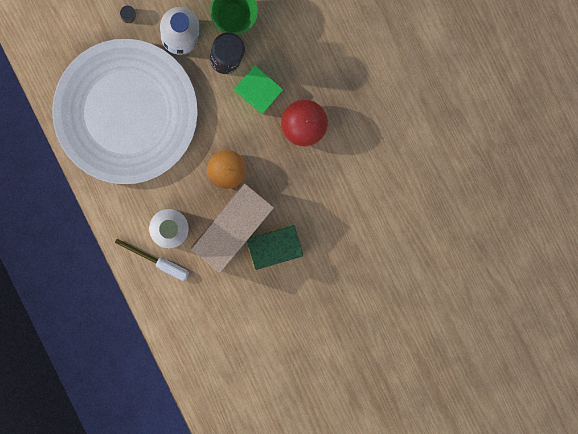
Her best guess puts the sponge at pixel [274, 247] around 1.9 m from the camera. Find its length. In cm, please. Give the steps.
Distance from the camera ≈ 198.4 cm
Opposite edges: (249, 254), (298, 240)
Apparent span = √((298 − 249)² + (254 − 240)²) = 51 px
Focal length ≈ 1170 px
Physical span = distance from the camera × apparent span ÷ focal length = 198.4 × 51 ÷ 1170 = 8.6 cm
